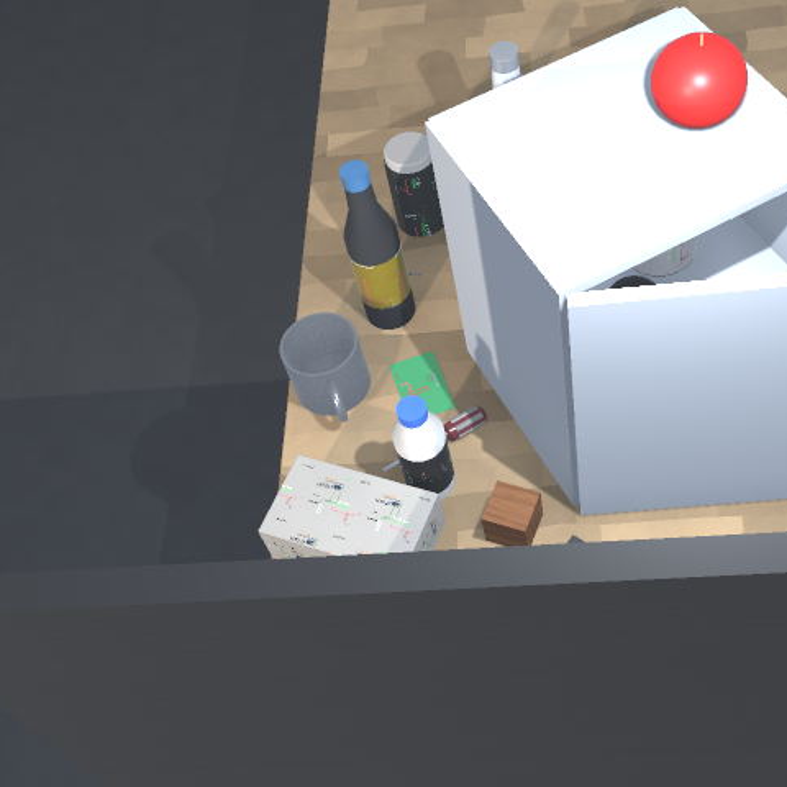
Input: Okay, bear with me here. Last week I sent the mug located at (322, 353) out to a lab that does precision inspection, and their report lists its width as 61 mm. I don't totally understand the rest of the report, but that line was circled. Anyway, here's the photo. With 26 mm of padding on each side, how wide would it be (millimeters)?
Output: 113 mm
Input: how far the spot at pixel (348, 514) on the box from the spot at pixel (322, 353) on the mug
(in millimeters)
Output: around 189 mm
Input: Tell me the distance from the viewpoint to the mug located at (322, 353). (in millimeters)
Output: around 983 mm
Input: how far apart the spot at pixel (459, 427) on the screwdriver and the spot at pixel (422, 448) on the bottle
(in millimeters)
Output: around 85 mm
